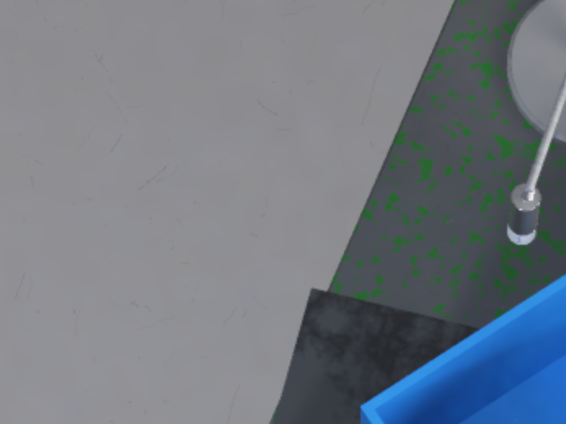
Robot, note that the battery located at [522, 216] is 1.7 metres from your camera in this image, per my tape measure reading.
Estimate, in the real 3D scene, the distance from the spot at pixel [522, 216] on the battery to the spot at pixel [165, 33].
1.01 metres.
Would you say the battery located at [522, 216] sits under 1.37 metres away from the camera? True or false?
False.
